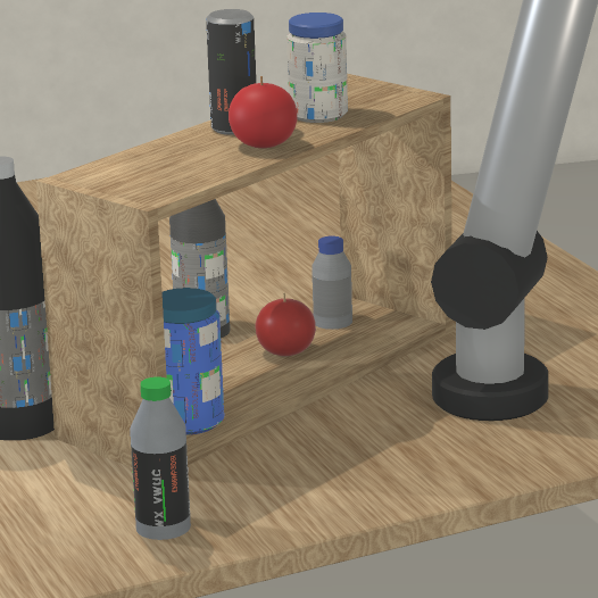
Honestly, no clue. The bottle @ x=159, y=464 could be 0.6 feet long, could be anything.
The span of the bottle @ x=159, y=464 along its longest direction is 0.5 feet.
